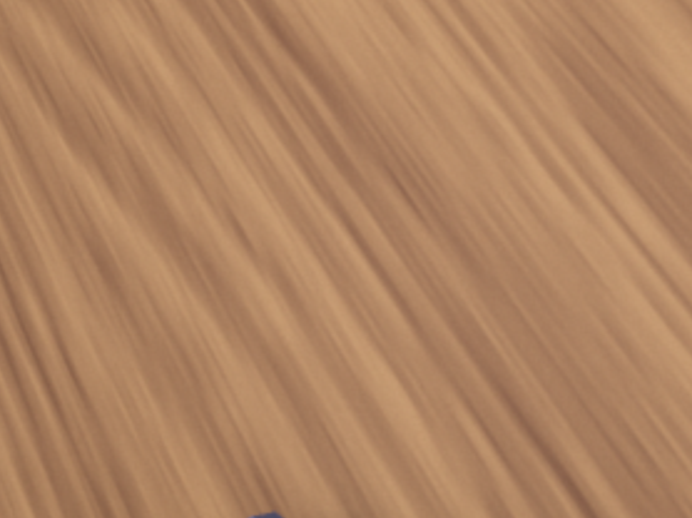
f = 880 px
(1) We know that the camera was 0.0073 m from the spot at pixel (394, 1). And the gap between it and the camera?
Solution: I think there's been a mix-up: it looks like 0.198 m, not 0.0073 m.
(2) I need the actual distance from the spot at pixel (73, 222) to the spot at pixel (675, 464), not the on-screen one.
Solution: Looks like 0.15 m.
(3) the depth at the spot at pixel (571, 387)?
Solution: It's roughly 0.17 m from the lens.
